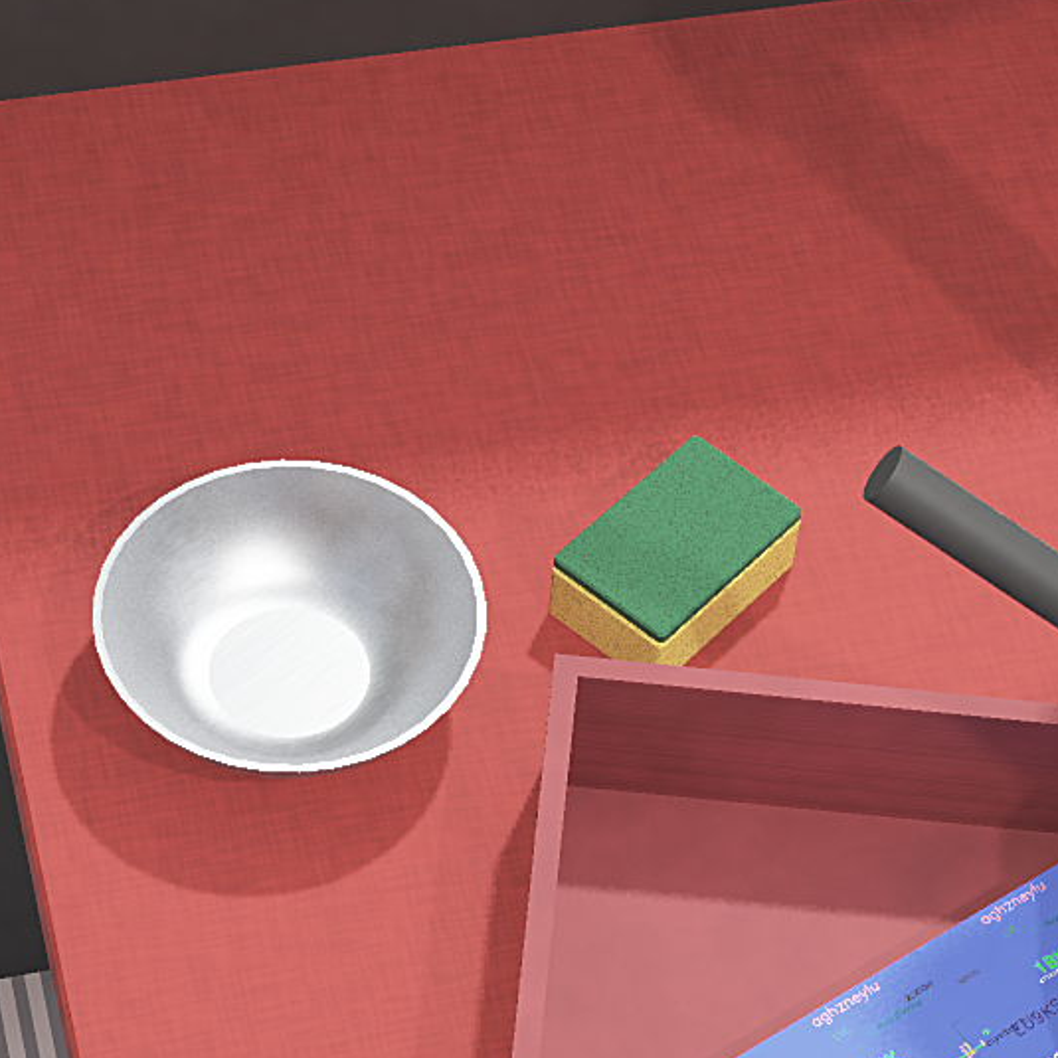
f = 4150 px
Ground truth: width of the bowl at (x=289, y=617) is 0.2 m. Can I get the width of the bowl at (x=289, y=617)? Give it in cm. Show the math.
True span = 20.0 cm (your figure)
There's nothing to calculate: the width is 20.0 cm.
